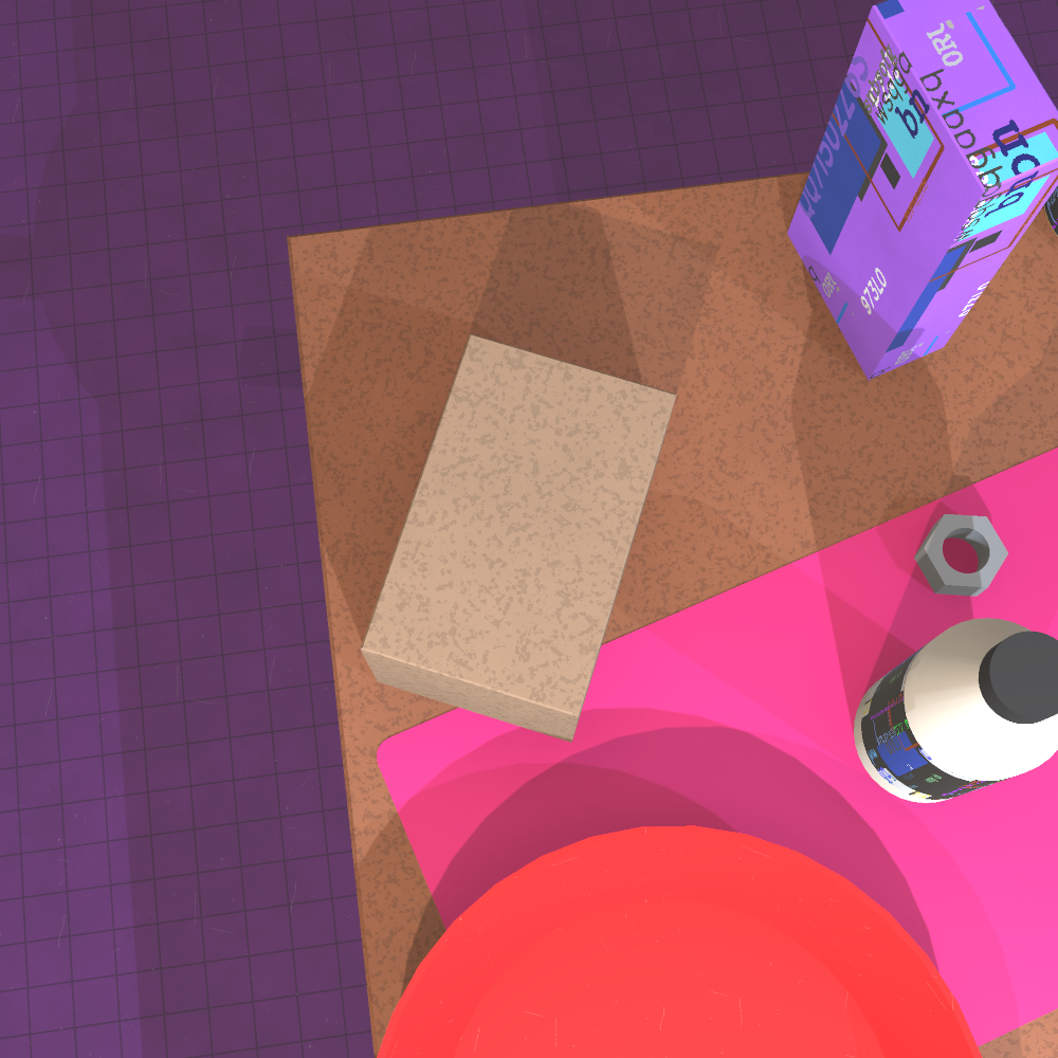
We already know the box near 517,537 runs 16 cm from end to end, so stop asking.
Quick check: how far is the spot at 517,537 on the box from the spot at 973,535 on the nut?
22.7 cm

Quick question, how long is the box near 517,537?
16 cm

